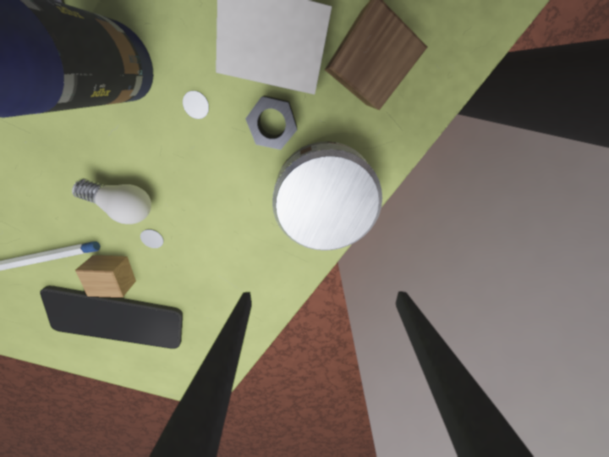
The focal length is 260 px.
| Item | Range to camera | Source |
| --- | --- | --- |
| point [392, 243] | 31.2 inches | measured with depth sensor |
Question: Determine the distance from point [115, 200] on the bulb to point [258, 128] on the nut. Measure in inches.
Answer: About 5 inches

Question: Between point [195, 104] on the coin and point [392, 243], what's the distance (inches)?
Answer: About 28 inches

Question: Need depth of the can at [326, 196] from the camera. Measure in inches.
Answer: About 7.7 inches

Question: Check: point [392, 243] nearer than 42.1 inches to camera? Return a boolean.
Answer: True

